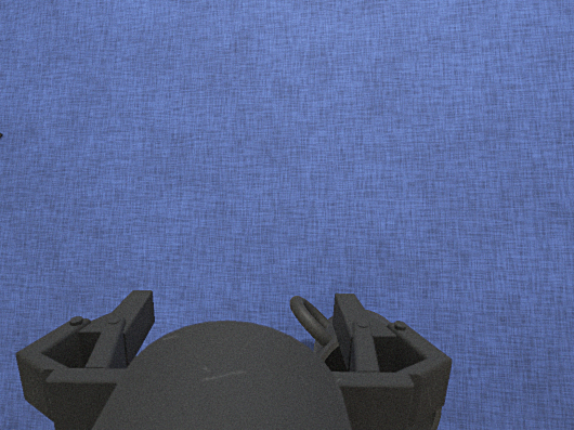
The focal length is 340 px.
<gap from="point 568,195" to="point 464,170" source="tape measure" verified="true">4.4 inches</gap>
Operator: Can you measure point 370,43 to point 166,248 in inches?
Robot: 14.8 inches.
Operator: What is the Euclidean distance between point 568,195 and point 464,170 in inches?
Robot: 4.4 inches.
